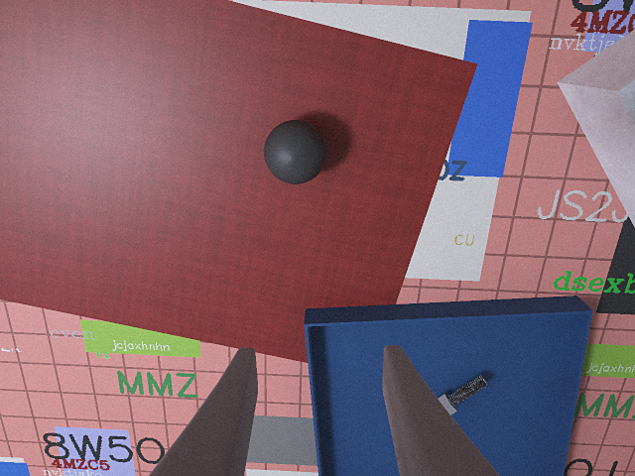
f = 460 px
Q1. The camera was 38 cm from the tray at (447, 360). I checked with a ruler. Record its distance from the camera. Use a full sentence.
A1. The depth of the tray at (447, 360) is 38 cm.

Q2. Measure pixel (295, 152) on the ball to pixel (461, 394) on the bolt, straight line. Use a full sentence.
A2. The distance from pixel (295, 152) on the ball to pixel (461, 394) on the bolt is 24.4 cm.

